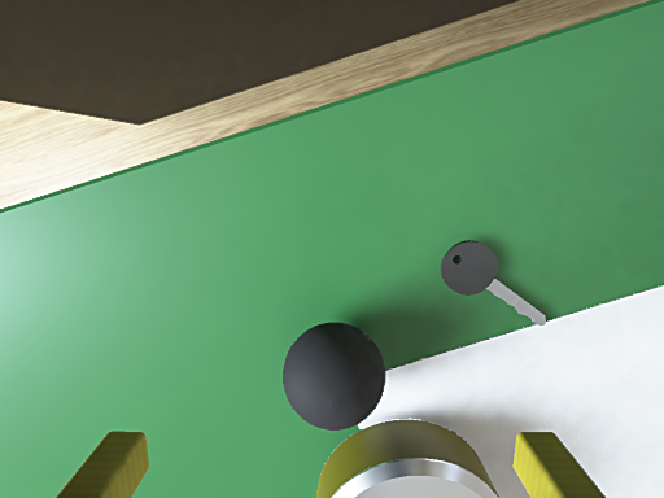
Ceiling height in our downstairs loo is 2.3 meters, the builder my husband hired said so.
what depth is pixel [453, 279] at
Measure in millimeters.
177 mm
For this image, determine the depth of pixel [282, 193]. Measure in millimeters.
173 mm
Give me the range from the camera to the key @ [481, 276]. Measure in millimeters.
177 mm
